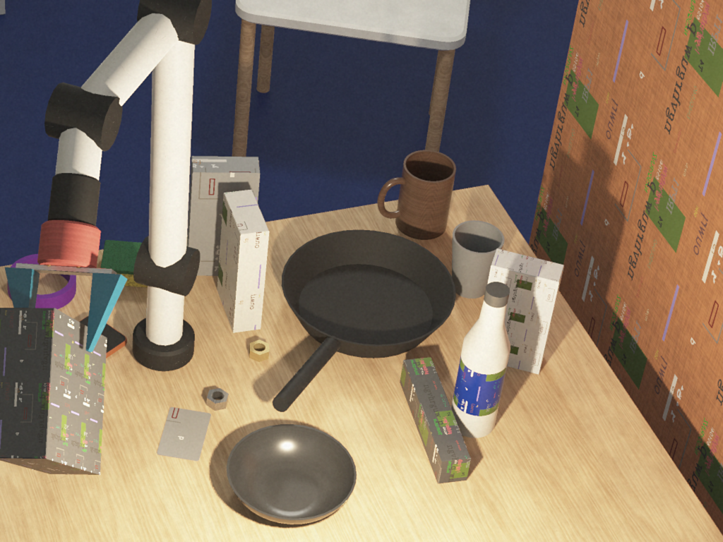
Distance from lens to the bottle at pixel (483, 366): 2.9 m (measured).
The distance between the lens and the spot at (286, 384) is 2.9 m.
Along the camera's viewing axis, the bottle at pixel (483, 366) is 2.9 m out.
